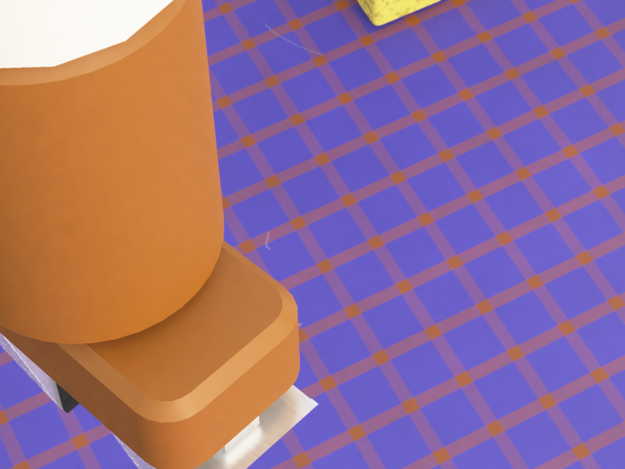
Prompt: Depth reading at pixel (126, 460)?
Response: 641 mm

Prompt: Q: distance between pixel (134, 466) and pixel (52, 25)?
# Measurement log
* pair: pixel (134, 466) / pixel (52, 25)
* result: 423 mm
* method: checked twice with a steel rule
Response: 423 mm

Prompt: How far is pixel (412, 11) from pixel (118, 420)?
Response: 481 mm

